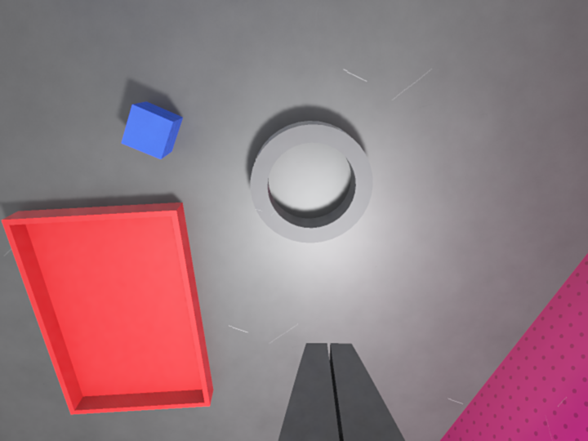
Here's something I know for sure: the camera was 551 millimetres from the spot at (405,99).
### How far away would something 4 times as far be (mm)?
2204

